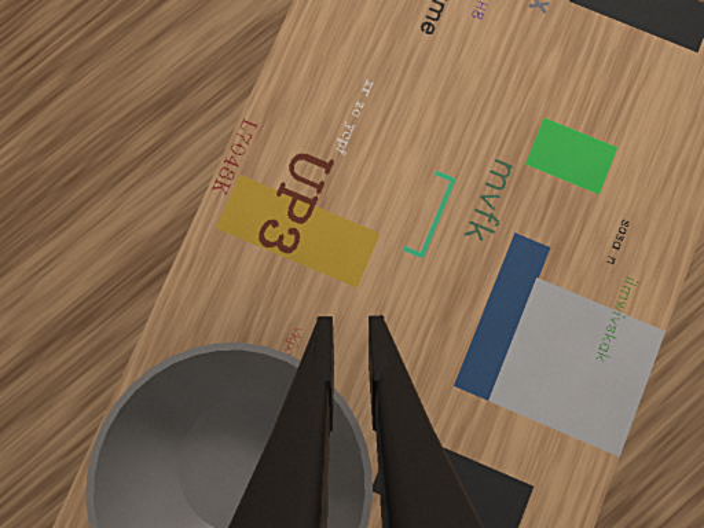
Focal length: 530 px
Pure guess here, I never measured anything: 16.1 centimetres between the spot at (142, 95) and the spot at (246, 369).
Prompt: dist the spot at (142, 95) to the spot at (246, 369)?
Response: About 14 centimetres apart.

